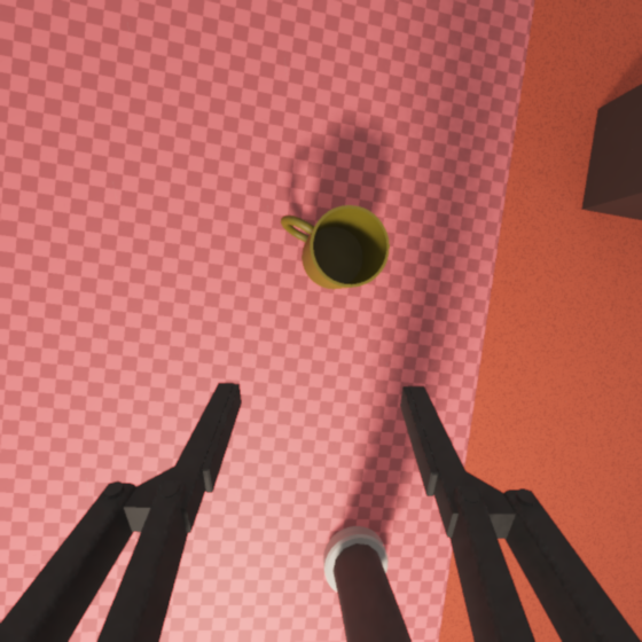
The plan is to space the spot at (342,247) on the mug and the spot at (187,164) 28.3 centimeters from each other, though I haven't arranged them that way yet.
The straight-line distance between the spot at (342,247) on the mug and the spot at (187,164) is 21.7 centimeters.
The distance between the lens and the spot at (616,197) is 132.2 centimeters.
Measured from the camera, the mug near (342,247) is 46.4 centimeters away.
